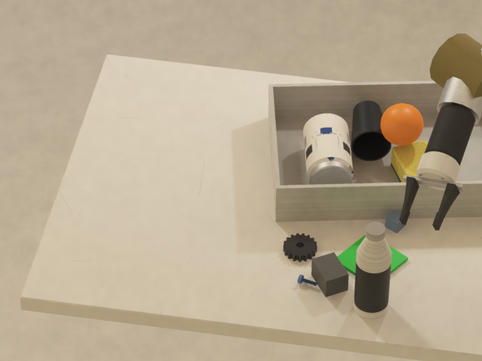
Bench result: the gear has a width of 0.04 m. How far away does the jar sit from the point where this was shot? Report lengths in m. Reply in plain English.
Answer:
Measured from the camera, the jar is 2.54 m away.
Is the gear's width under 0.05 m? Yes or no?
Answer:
Yes
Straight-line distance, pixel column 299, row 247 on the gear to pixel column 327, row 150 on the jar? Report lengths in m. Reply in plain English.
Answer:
Taking depth into account, pixel column 299, row 247 on the gear and pixel column 327, row 150 on the jar are 0.13 m apart.
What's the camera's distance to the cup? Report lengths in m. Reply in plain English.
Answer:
The camera is separated from the cup by 2.64 m.
